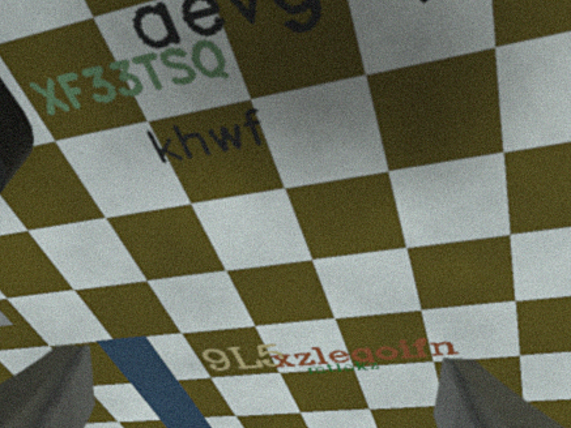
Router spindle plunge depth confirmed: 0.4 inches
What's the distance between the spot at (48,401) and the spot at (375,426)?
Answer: That's roughly 9.1 inches.
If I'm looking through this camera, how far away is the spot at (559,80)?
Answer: Looks like 6.6 inches.
